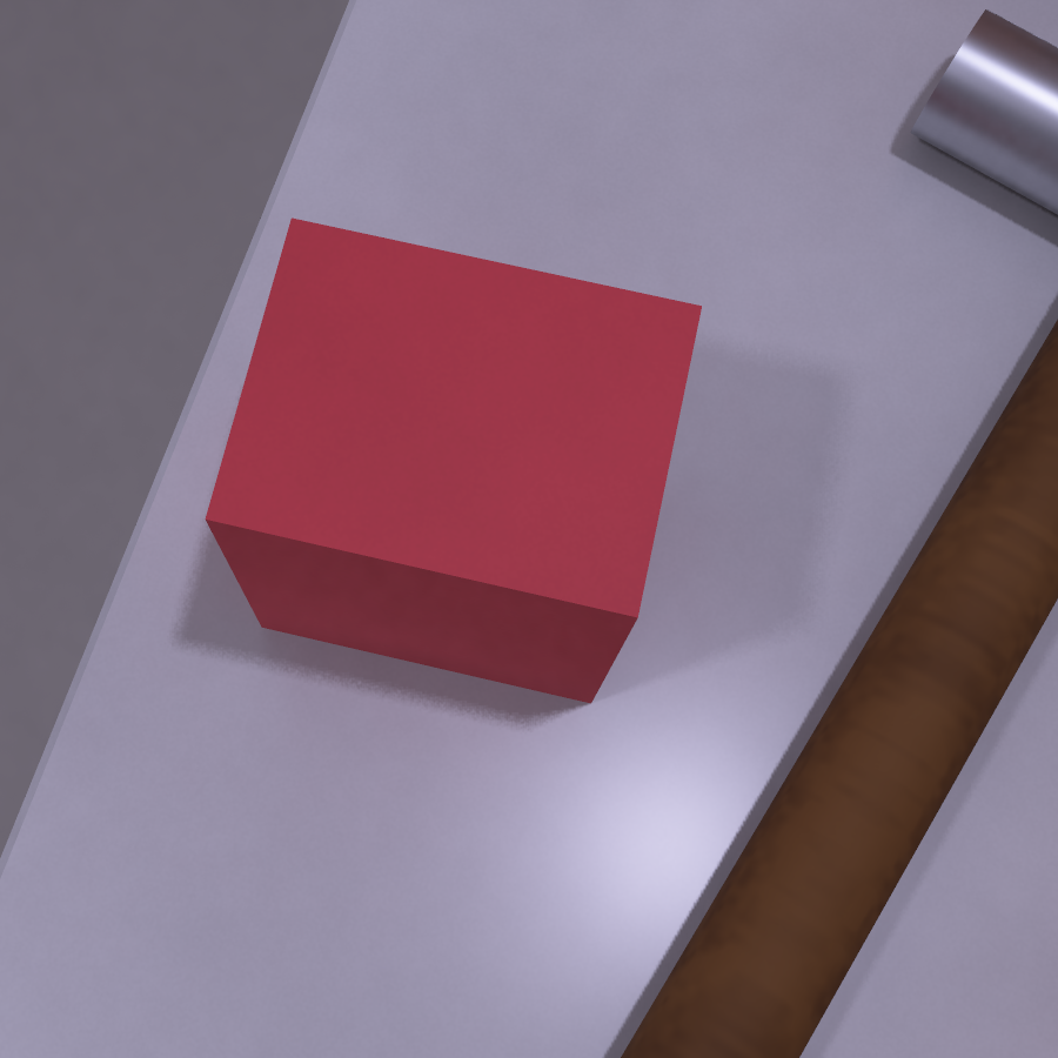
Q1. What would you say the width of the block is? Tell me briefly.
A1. My estimate is 6 cm.

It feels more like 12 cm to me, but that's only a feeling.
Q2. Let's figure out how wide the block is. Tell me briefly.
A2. 6 cm or so.

